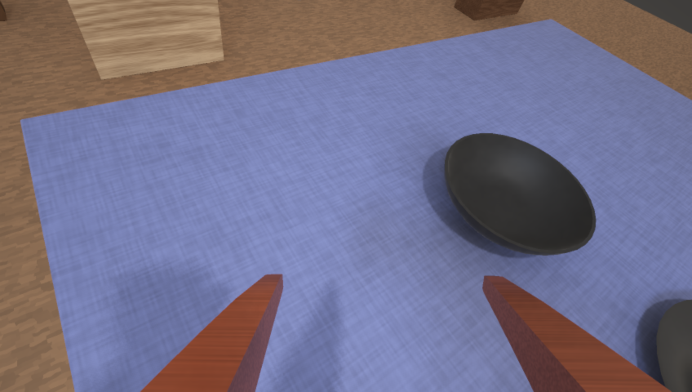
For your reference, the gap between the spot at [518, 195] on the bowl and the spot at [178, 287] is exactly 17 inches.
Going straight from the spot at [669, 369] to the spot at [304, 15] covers 117.5 inches.
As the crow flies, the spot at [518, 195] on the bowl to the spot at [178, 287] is 17 inches.
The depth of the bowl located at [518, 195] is 18.5 inches.
